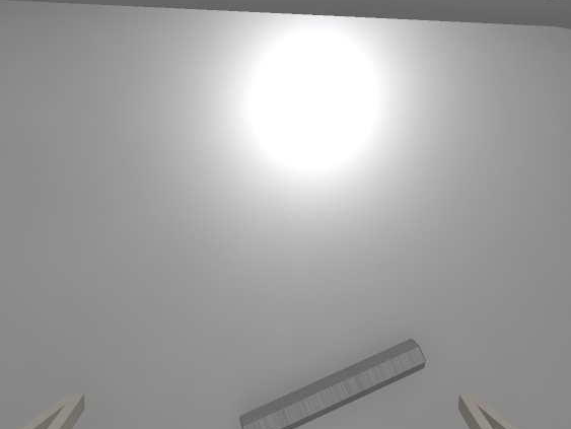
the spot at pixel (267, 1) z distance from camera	7 in
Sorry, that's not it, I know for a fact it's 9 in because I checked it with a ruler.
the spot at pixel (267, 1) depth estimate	9 in
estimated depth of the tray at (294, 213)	9 in
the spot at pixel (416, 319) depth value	8 in
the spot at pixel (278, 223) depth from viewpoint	9 in
